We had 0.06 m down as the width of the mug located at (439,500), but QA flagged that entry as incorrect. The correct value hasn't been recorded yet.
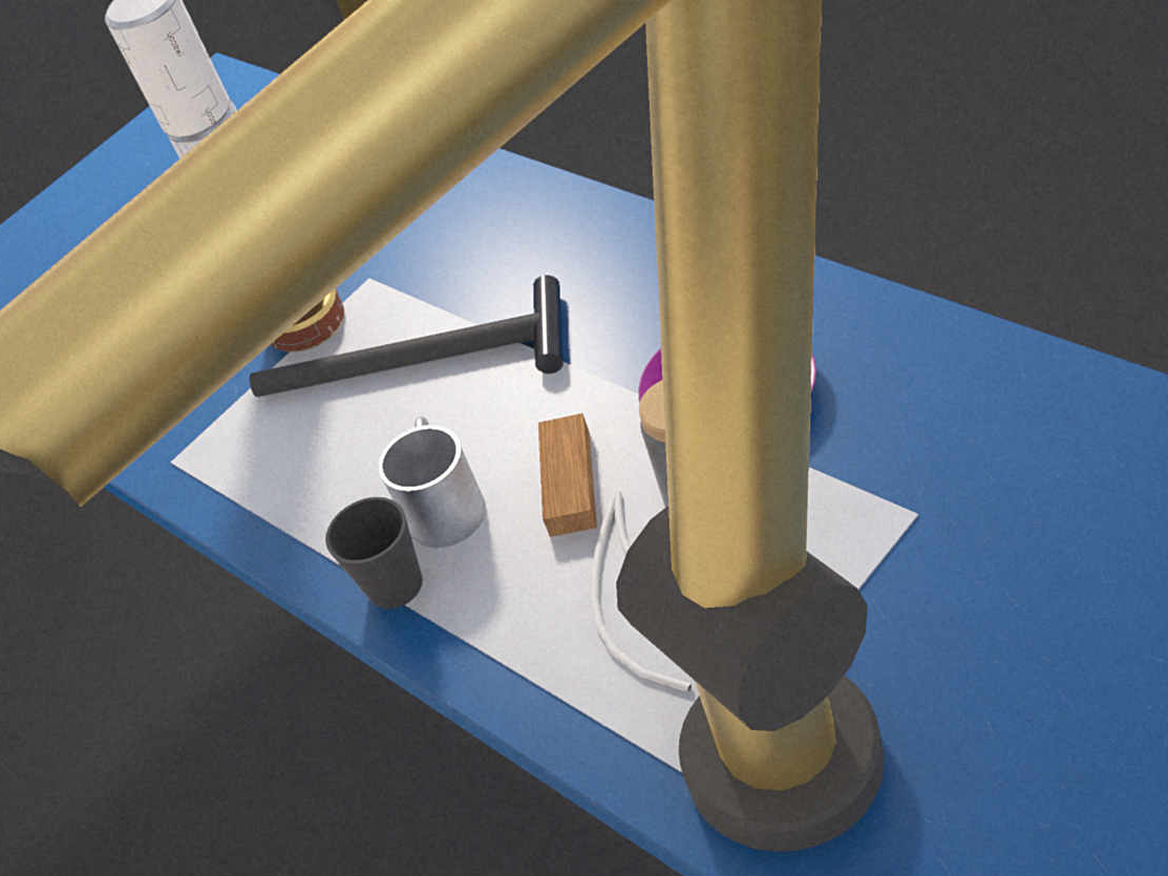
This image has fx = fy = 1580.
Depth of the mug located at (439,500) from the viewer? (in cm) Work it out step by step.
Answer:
True span: about 6.7 cm
Edge pixels: (395, 501), (468, 464)
Span in pixels = sqrt((468 - 395)^2 + (501 - 464)^2) = 82 px
Depth = focal length * true span / span in pixels = 1580 * 6.7 / 82 = 129.1 cm
